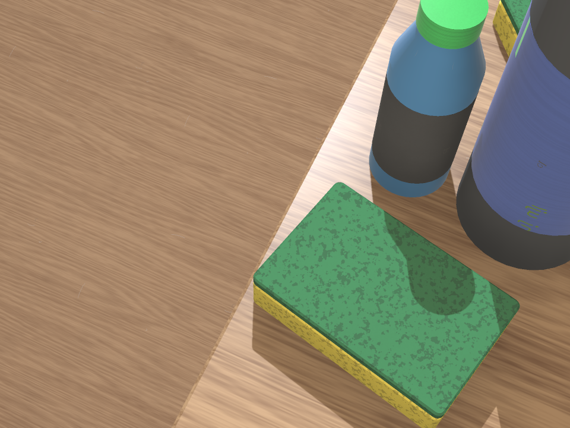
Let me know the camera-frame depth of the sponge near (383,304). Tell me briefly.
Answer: Close to 423 mm.
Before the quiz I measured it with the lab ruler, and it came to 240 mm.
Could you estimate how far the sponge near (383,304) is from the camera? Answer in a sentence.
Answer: That's 240 mm.
